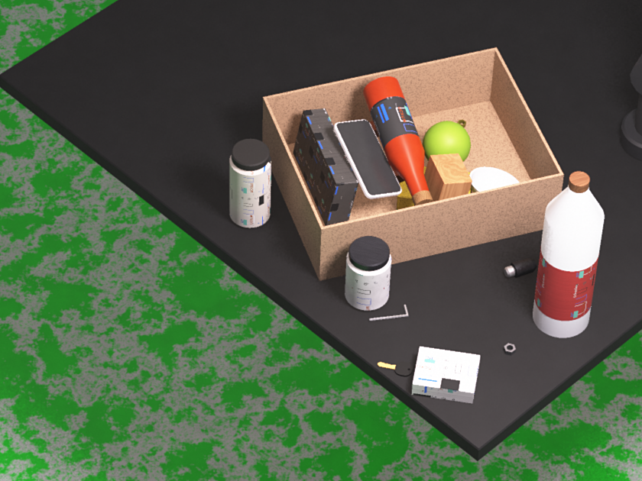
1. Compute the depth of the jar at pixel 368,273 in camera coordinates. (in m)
4.3 meters or so.
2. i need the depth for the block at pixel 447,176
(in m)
The depth is 4.42 meters.
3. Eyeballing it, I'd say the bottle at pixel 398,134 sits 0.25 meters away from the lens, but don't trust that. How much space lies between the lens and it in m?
Looks like 4.44 meters.
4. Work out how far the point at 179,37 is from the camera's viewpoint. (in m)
The camera is 4.77 meters from the point at 179,37.
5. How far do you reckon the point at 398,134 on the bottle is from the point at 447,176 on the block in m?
Looks like 0.1 meters.
